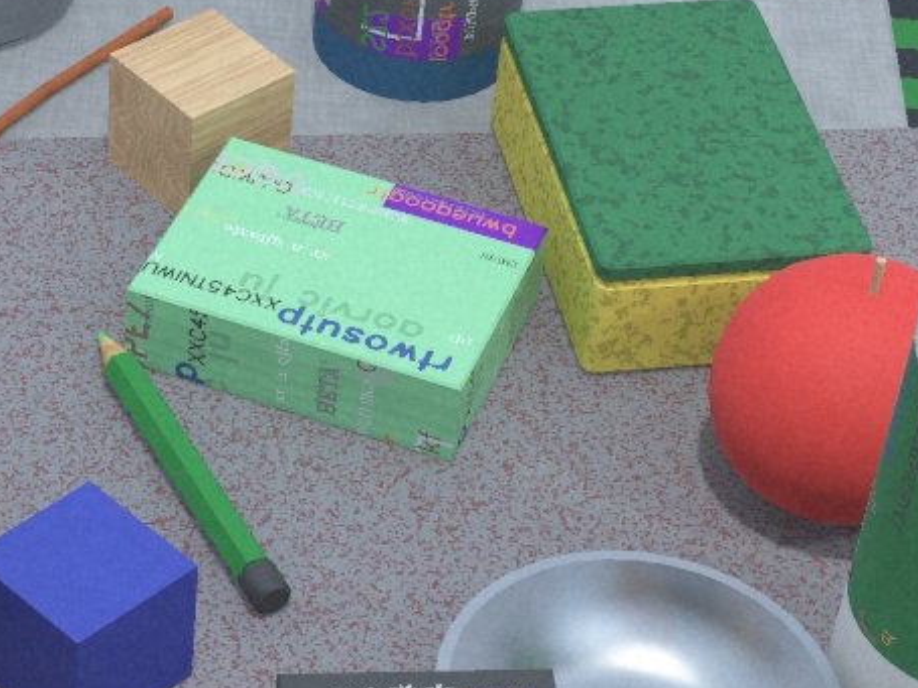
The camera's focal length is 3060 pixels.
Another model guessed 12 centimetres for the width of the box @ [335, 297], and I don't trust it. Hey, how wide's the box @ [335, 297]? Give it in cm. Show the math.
Depth: about 80.2 cm
Opposite edges: (162, 240), (511, 348)
Size in the image = sqrt((511 - 162)^2 + (348 - 240)^2) = 365 px
Actual size = depth * size in the image / focal length = 80.2 * 365 / 3060 = 9.6 cm
